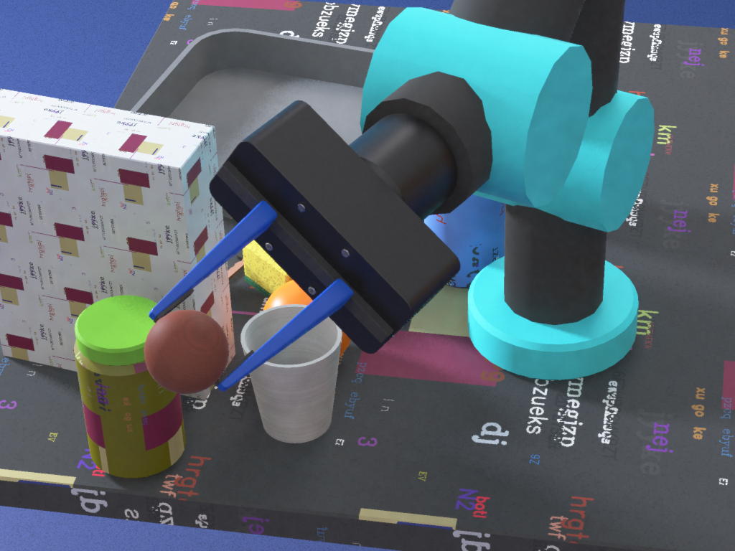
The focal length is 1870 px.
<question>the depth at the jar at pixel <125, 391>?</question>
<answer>128.4cm.</answer>
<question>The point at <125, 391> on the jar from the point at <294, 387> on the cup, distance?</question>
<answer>12.1cm.</answer>
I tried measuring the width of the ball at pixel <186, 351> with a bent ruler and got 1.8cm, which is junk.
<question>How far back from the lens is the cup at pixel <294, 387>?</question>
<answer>132.3cm.</answer>
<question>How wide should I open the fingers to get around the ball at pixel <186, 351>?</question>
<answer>4.2cm.</answer>
